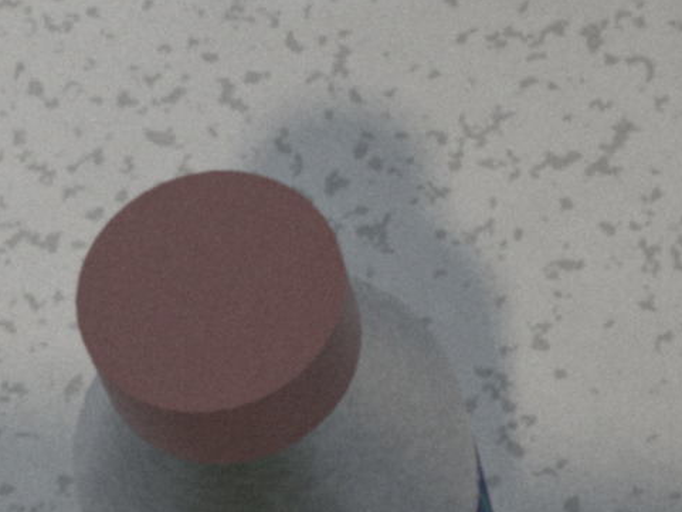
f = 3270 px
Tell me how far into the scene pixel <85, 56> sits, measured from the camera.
52.6 centimetres.
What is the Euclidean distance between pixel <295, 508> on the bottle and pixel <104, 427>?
2.5 centimetres.
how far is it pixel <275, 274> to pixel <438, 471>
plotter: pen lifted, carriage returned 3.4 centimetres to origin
3.8 centimetres.
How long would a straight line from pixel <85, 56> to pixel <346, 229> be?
5.5 centimetres.
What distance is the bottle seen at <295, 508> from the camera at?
36.8 centimetres.
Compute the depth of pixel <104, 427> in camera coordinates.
37.7 centimetres.
